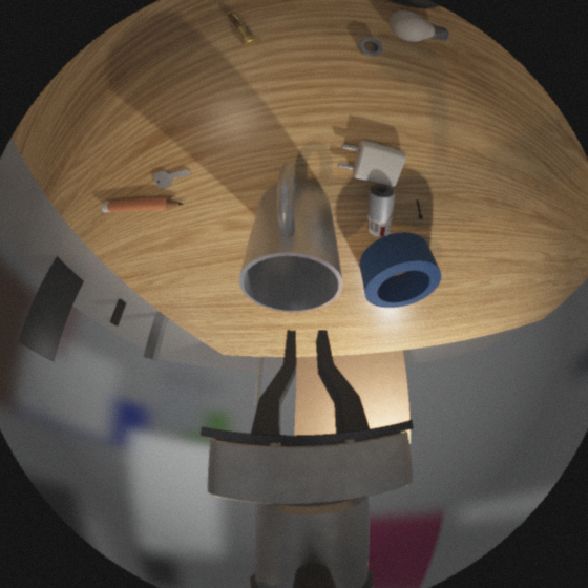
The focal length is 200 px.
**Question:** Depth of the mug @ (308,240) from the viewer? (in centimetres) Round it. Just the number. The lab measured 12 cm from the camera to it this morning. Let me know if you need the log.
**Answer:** 12

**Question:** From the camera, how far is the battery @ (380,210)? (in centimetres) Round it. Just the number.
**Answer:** 16

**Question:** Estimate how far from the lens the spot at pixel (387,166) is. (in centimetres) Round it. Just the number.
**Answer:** 13

